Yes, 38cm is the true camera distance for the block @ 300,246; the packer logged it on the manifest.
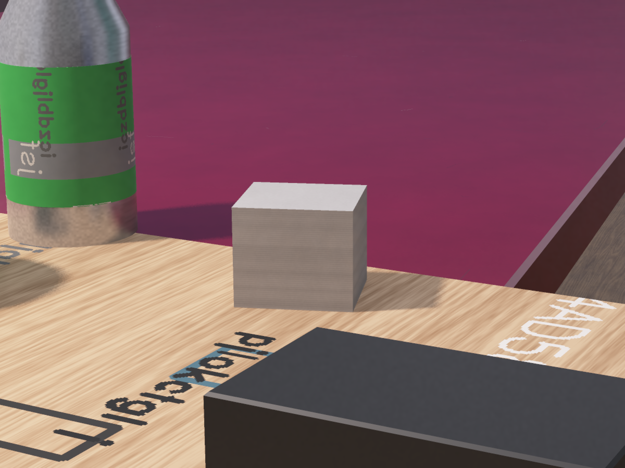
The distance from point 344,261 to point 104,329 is 6.3cm.
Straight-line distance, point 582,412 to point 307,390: 4.8cm.
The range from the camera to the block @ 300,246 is 38cm.
